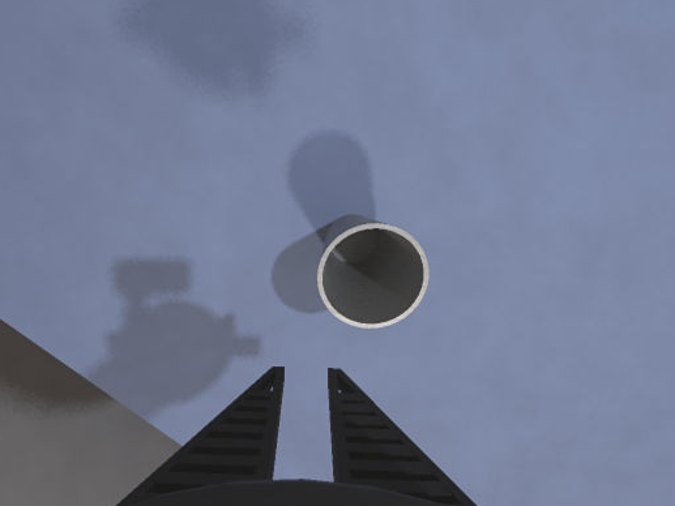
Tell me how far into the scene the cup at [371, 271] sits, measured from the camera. approx. 28.2 centimeters
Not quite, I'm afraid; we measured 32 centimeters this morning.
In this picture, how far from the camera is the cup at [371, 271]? 32 centimeters
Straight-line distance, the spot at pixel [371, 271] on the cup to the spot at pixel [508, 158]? approx. 17.4 centimeters
